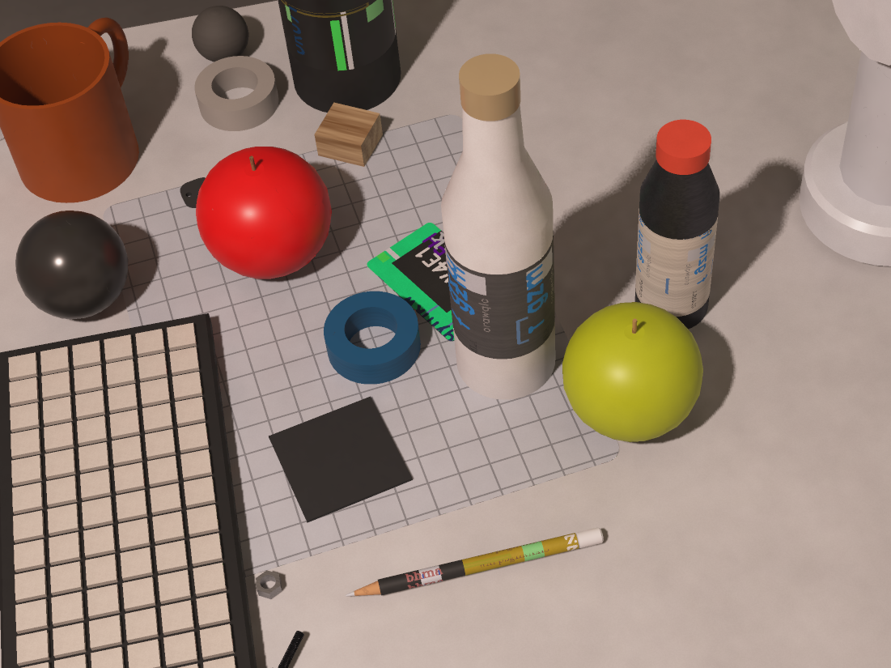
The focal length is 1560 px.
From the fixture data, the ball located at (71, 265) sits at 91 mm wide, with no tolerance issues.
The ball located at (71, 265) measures 91 mm across.
